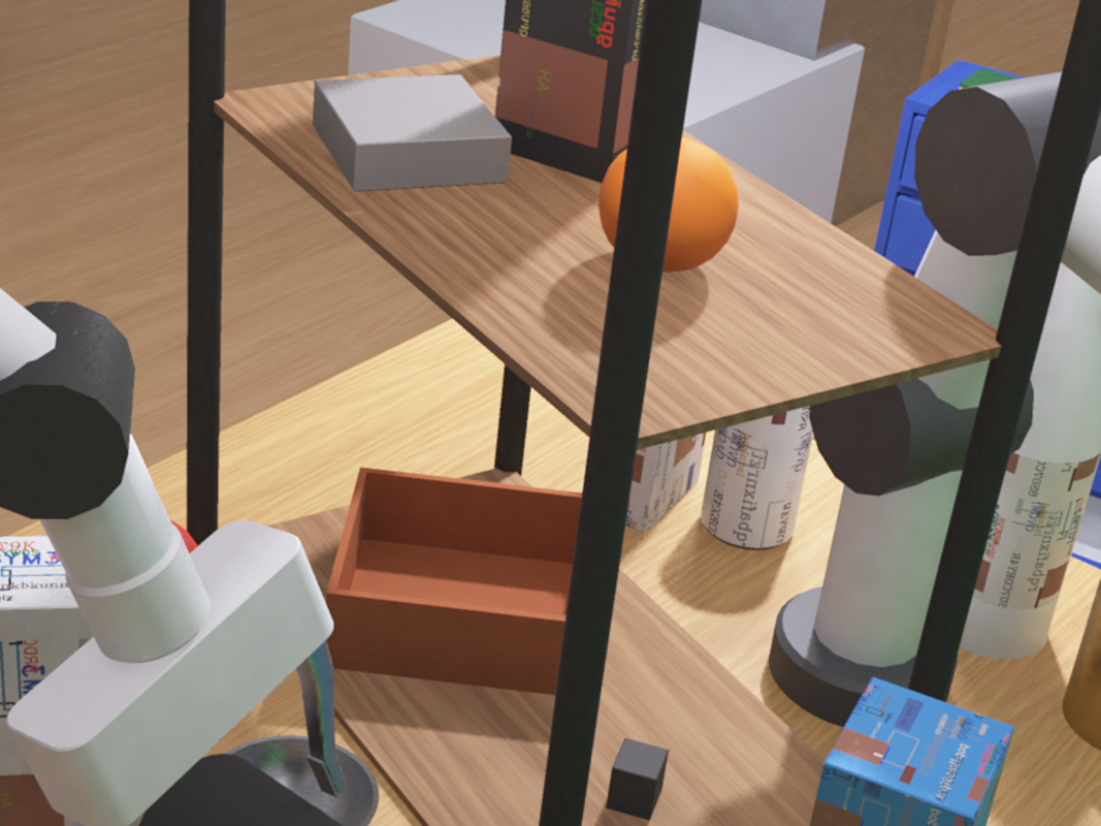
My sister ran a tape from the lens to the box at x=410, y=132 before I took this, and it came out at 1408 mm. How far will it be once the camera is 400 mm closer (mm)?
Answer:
1008 mm
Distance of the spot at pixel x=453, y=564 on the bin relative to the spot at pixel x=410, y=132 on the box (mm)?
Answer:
472 mm
